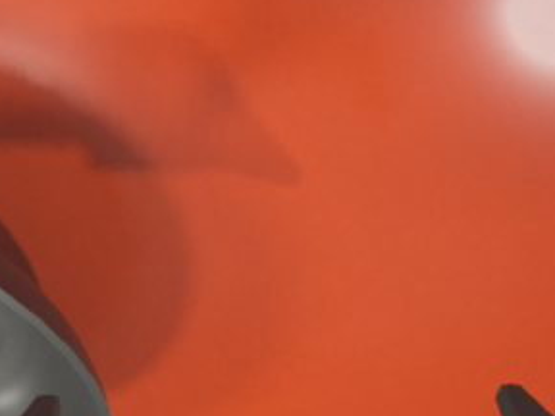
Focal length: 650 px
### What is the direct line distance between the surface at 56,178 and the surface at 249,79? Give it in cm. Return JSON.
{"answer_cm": 6.1}

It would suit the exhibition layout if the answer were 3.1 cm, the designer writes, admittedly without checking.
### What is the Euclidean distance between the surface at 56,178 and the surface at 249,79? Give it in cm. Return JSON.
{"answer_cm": 6.1}

